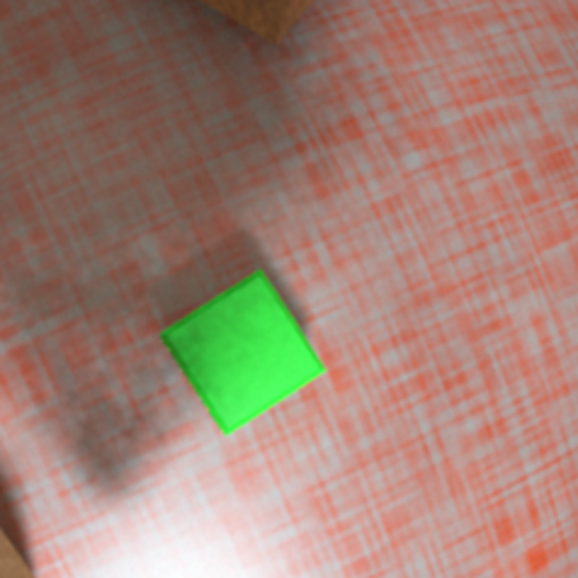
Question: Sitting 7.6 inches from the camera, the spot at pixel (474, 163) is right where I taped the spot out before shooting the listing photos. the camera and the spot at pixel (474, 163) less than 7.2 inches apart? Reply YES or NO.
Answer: NO

